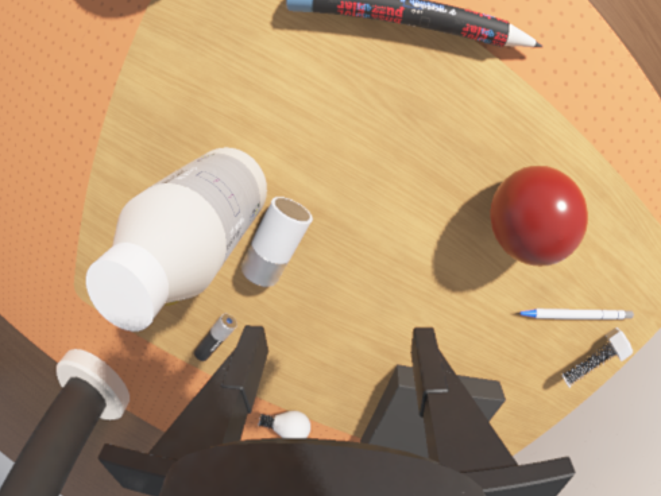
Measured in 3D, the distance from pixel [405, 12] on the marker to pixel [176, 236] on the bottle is 149 mm.
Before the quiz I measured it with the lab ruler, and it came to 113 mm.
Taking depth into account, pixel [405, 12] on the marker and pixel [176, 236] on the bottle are 113 mm apart.
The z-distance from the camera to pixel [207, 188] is 120 mm.
